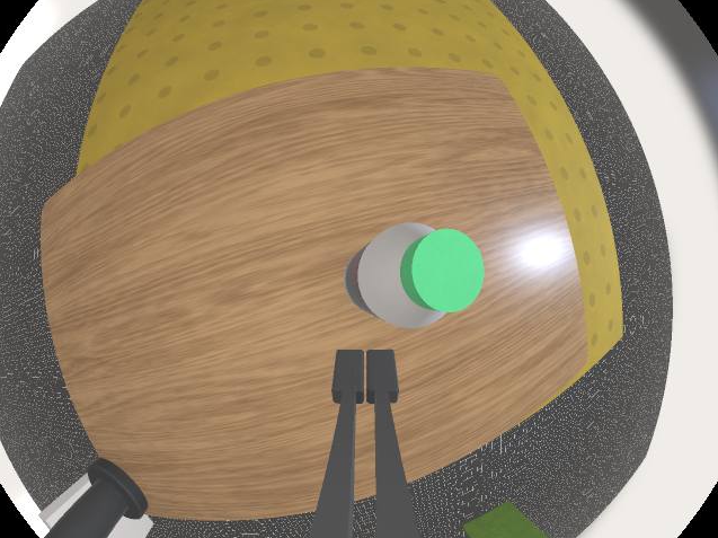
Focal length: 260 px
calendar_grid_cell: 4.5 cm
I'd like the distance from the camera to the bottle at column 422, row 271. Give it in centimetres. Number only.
8.6
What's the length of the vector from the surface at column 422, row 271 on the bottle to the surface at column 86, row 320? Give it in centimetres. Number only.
31
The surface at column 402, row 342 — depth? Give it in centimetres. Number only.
20.5
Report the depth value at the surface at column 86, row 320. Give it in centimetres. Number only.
15.5
